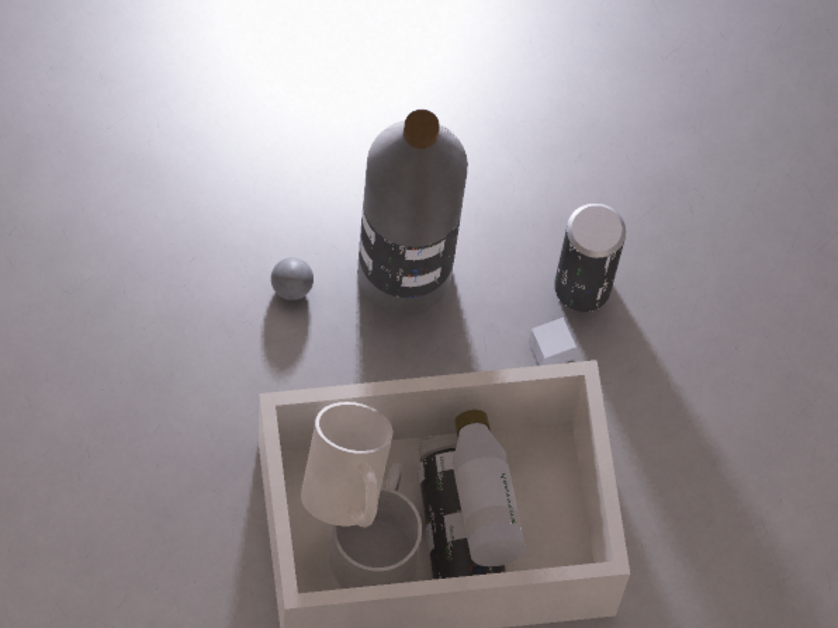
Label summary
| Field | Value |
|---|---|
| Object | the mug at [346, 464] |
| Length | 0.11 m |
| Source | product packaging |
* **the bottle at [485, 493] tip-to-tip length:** 0.15 m
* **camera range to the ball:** 3.21 m
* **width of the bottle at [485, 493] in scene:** 0.05 m
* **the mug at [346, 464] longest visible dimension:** 0.11 m
